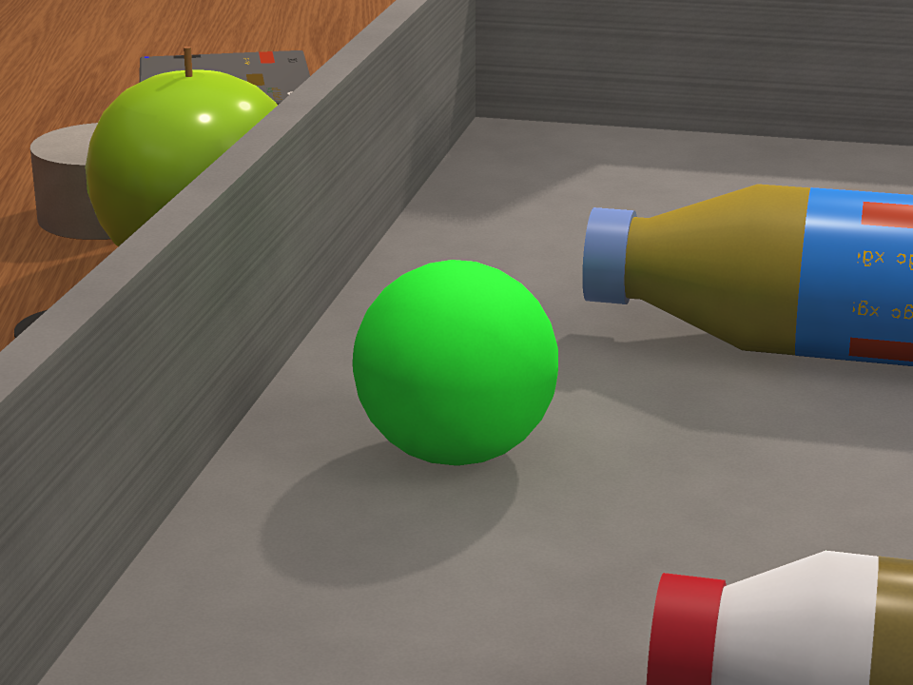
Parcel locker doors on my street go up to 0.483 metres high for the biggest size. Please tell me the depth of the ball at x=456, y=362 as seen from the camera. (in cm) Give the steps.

Actual size ≈ 5.5 cm
Edges: (353, 362), (557, 362)
Apparent size = 557 − 353 = 204 px
Focal length ≈ 1840 px
Distance = focal length × actual size ÷ apparent size = 1840 × 5.5 ÷ 204 = 49.6 cm
